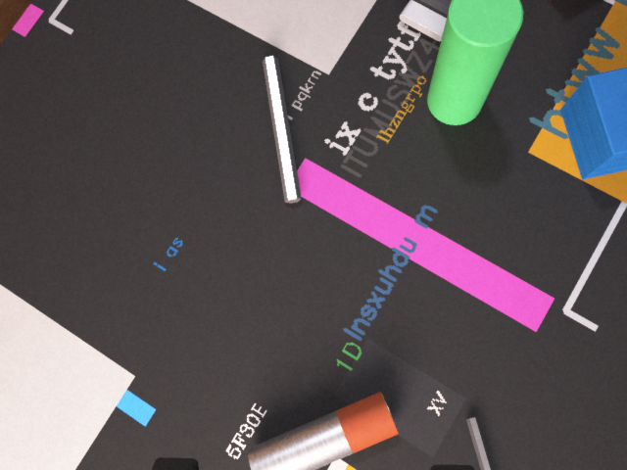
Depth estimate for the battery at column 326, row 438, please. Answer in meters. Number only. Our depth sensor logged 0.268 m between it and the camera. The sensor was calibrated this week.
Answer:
0.268
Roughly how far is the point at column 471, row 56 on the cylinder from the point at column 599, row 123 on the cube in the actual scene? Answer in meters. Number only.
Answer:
0.076
